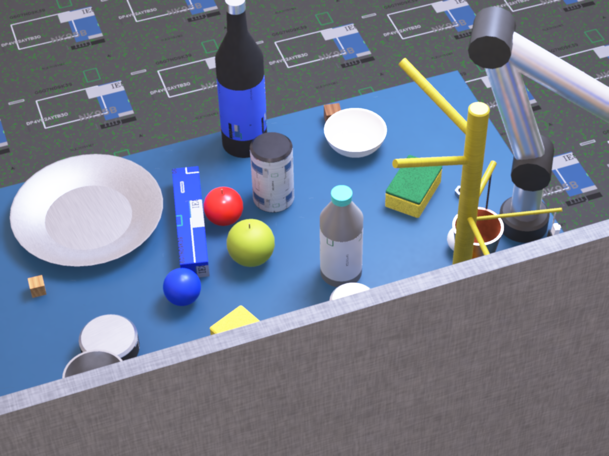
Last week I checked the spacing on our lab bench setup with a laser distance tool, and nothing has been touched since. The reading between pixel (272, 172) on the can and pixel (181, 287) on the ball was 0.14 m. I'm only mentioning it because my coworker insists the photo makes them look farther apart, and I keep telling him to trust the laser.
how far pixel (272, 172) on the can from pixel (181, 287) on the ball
The stated value is 0.14 m.
